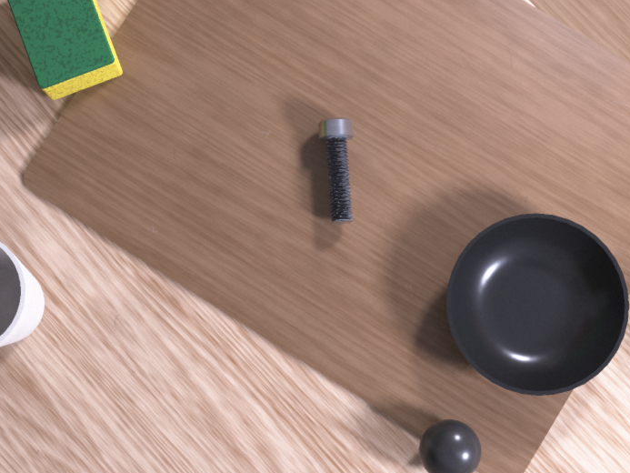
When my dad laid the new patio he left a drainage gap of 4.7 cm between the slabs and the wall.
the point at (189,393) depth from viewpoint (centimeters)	82.2
